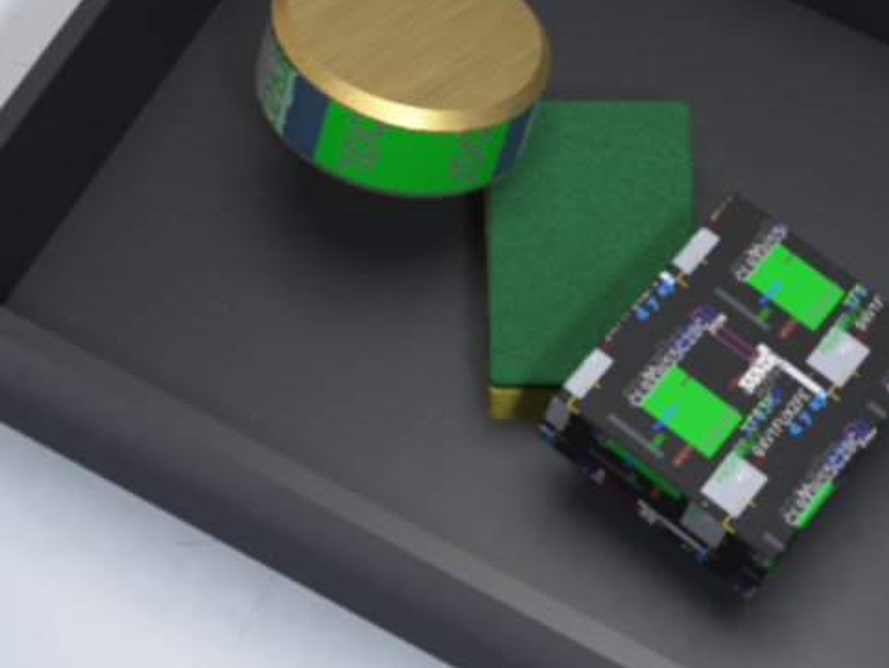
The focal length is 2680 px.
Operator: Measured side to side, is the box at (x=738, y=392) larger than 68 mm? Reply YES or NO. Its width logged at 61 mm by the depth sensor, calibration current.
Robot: NO
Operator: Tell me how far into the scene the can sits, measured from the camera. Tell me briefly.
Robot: The camera is separated from the can by 626 mm.
